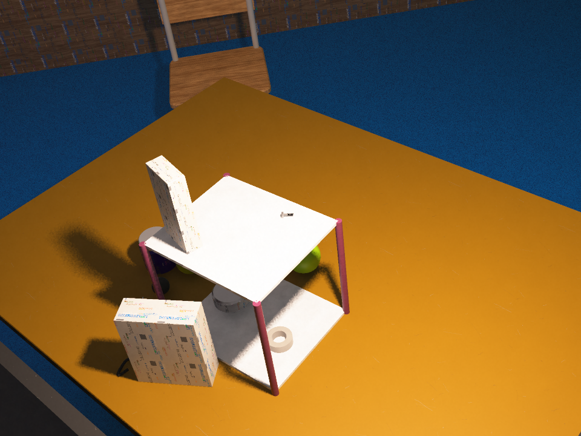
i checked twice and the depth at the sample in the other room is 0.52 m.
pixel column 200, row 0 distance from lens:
3.2 m.
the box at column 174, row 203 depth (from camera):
1.3 m.
